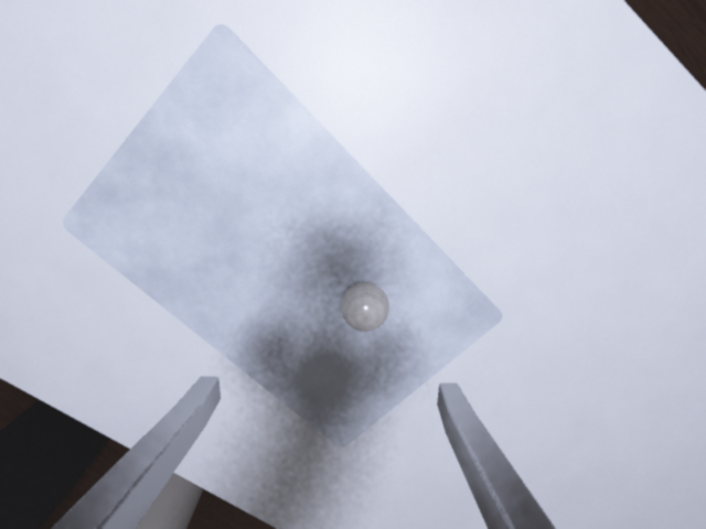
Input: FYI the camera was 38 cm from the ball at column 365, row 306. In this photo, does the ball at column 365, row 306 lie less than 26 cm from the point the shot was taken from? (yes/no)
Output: no
